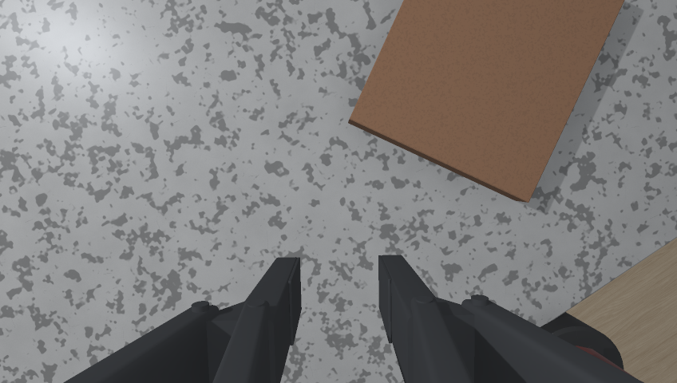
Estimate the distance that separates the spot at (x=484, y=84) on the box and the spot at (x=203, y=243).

Roughly 286 millimetres

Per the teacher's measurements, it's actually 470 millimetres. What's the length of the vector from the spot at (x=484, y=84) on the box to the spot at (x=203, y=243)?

470 millimetres

